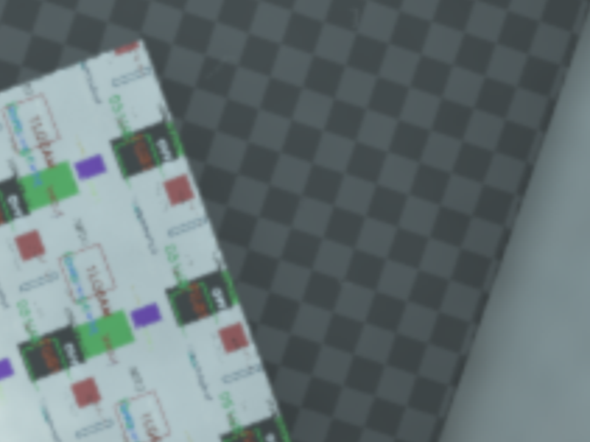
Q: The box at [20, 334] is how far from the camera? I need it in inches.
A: 13.9 inches
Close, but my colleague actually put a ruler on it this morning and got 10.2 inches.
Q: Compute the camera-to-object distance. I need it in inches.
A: 10.2 inches
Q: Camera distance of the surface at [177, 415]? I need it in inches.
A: 10.5 inches
